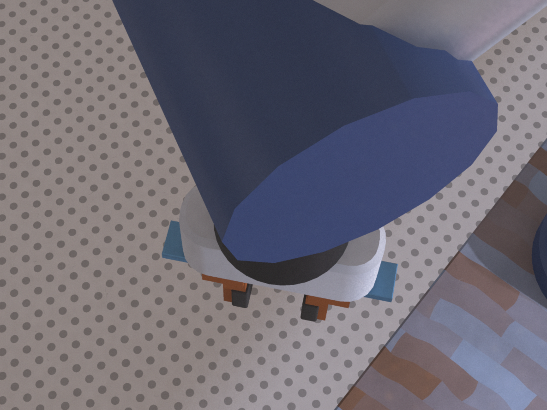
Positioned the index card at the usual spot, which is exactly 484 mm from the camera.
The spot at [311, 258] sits 453 mm from the camera.
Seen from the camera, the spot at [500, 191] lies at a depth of 1931 mm.
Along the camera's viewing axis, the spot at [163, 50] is 339 mm out.
